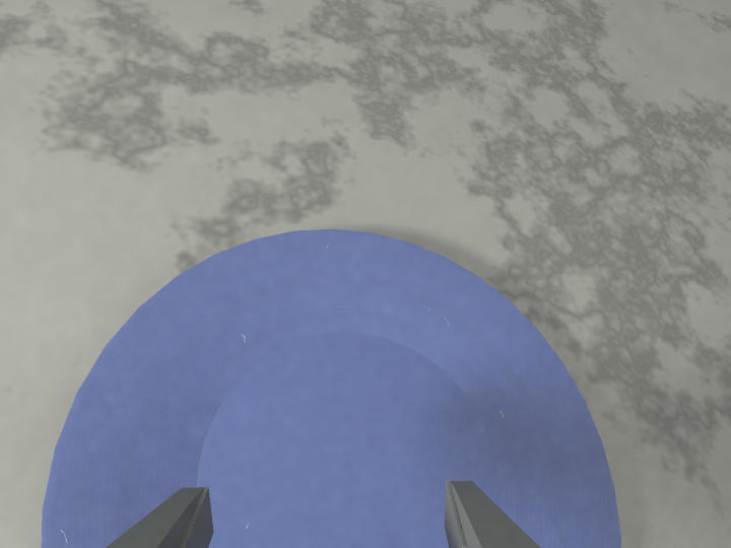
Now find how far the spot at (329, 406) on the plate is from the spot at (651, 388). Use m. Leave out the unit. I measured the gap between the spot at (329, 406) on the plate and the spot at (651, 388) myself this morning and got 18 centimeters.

0.18

